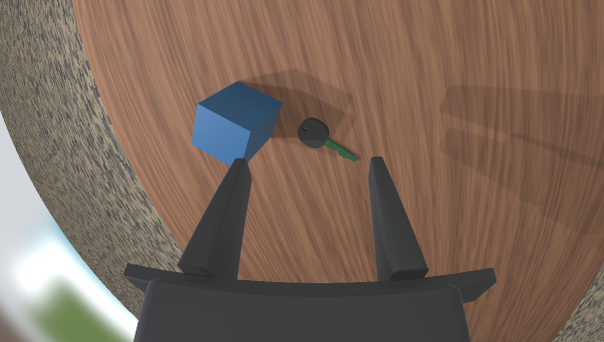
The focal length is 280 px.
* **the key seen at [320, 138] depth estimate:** 0.207 m
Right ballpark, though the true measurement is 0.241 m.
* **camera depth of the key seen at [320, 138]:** 0.241 m
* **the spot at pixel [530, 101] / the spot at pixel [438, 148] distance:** 0.089 m
